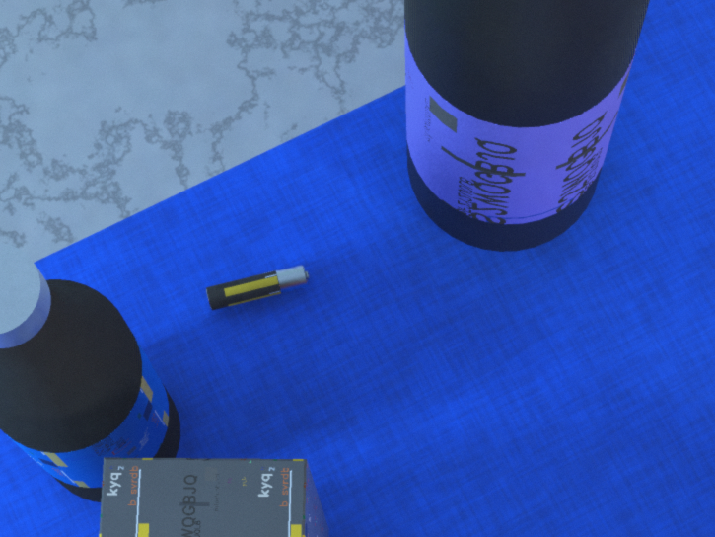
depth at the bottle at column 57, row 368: 621 mm
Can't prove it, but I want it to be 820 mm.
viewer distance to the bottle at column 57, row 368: 621 mm
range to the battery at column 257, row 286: 799 mm
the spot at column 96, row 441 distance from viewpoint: 673 mm
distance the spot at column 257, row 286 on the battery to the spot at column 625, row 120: 185 mm
